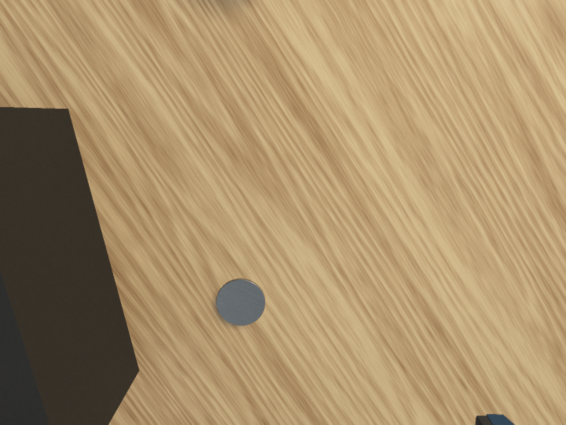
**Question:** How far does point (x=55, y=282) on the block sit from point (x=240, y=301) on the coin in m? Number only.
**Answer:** 0.082

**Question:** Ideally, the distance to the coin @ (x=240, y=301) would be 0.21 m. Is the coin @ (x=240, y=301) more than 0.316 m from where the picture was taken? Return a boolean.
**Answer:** false

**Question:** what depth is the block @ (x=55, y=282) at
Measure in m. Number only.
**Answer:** 0.172

